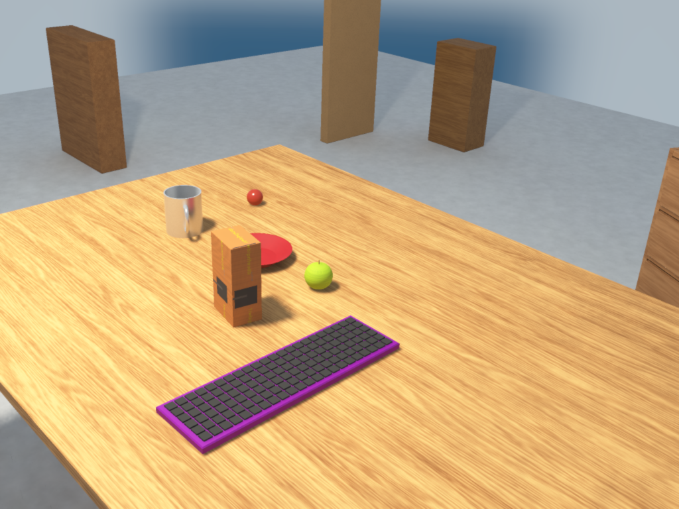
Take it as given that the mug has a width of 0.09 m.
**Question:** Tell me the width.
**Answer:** 0.09 m

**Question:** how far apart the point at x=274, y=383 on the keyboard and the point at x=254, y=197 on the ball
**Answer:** approximately 0.83 m

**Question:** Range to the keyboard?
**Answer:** approximately 1.37 m

